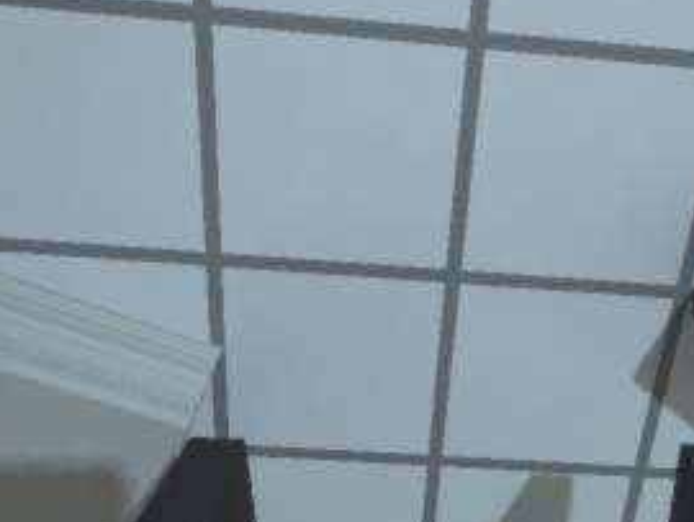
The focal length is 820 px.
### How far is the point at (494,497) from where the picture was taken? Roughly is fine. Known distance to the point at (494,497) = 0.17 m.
0.17 m, going by the figure you gave.

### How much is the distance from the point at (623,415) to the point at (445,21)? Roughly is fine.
Straight line: 0.08 m.

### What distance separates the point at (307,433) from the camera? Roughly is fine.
It's 0.17 m away.

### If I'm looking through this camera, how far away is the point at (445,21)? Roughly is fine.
Depth: 0.13 m.

